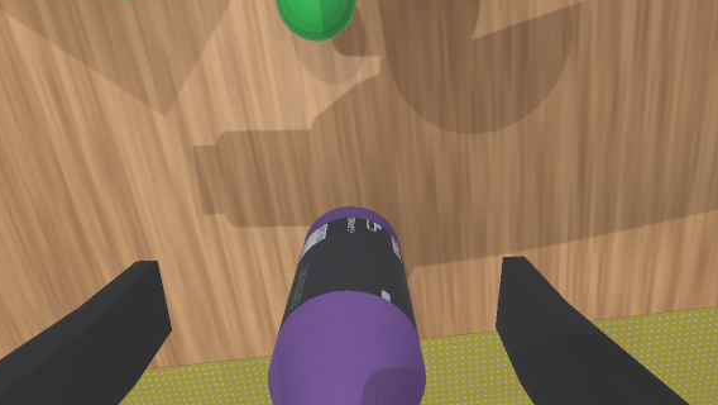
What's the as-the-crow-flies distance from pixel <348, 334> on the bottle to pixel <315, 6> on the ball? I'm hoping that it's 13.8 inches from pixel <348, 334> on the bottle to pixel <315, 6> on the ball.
4.3 inches
